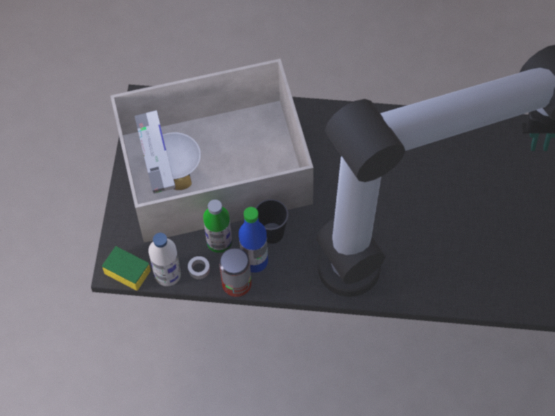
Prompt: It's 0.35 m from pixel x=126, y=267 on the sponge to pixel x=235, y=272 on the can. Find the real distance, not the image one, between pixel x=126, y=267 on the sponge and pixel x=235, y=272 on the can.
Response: 0.35 m

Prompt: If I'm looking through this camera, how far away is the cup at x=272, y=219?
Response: About 3.97 m

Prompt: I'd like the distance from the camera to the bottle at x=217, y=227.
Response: About 3.81 m

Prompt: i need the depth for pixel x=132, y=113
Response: About 4.05 m

